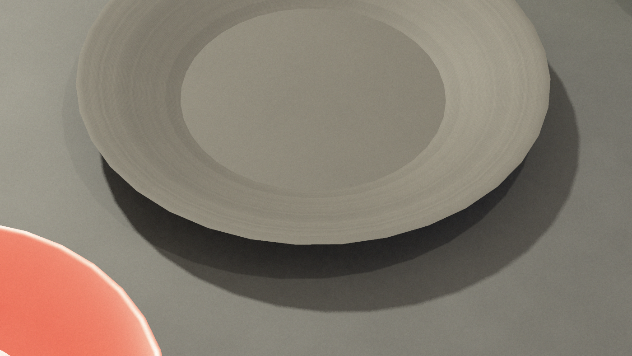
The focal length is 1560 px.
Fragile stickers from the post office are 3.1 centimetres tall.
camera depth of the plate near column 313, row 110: 68.4 centimetres
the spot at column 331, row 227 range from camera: 61.9 centimetres
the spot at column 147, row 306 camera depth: 61.2 centimetres
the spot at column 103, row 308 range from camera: 58.5 centimetres
